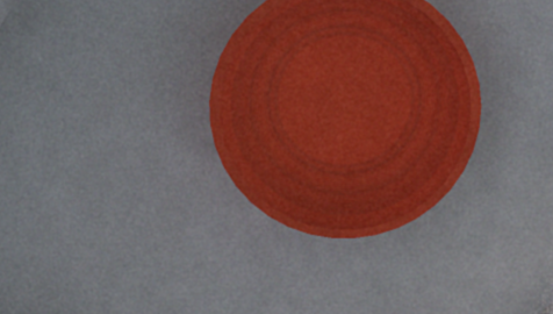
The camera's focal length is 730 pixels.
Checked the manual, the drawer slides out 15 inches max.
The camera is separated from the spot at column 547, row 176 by 9 inches.
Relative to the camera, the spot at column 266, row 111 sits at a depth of 9 inches.
